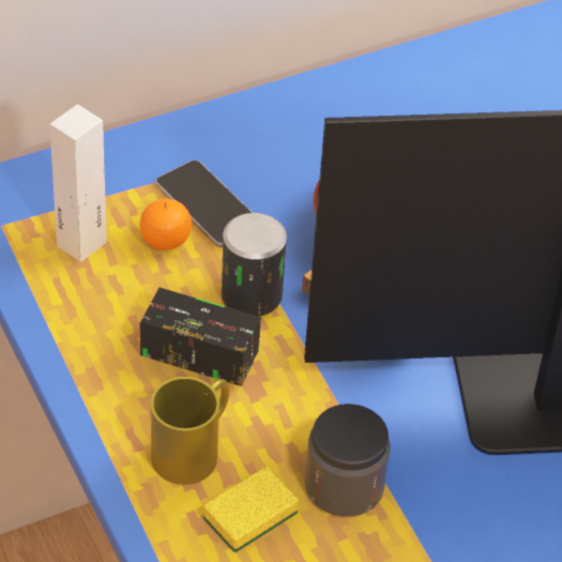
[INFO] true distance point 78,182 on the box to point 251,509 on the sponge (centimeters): 45
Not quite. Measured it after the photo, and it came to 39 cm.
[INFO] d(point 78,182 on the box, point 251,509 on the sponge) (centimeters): 39
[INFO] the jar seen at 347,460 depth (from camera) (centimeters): 173
